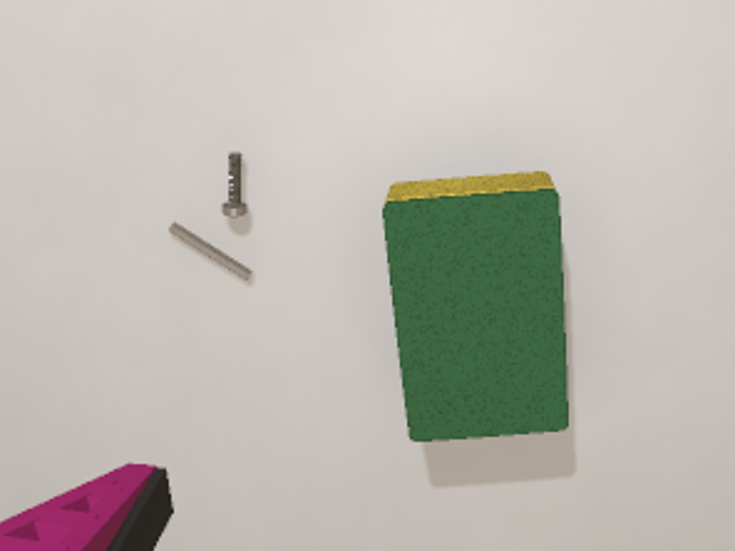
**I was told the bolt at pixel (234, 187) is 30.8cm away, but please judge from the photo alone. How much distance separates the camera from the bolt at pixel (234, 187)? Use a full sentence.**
The bolt at pixel (234, 187) sits 38.1cm from the camera.

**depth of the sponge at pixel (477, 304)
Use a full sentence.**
Along the camera's viewing axis, the sponge at pixel (477, 304) is 35.4cm out.

